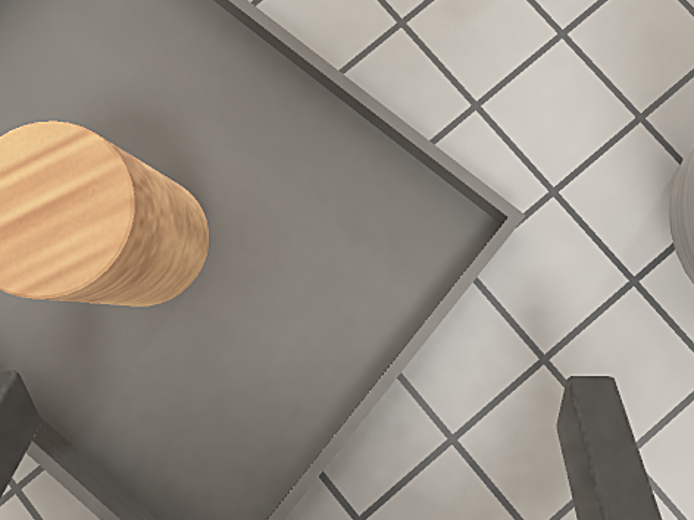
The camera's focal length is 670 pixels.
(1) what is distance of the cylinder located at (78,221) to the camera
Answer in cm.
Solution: Somewhere near 11.8 centimetres.
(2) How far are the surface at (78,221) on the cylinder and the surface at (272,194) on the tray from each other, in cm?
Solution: Around 5.2 centimetres, point to point.
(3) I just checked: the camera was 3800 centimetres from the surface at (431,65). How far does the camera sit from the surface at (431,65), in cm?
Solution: It looks closer to 16.3 centimetres, so I'd double-check that 3800 centimetres.
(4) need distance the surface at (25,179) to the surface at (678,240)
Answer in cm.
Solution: approx 13.5 centimetres
